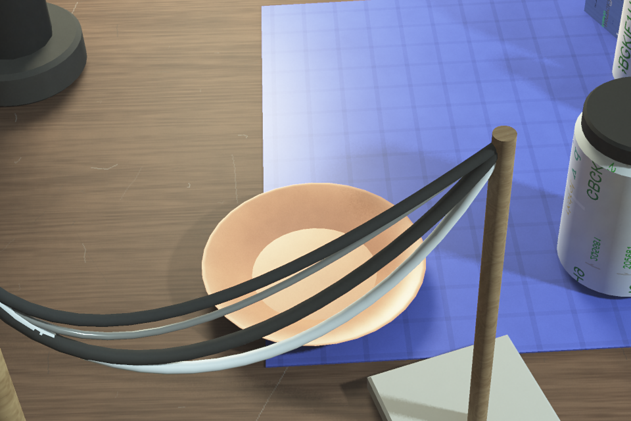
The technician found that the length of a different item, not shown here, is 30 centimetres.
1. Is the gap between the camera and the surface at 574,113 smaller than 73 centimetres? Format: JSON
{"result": false}
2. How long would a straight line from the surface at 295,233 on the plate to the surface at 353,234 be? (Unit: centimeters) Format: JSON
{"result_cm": 30.5}
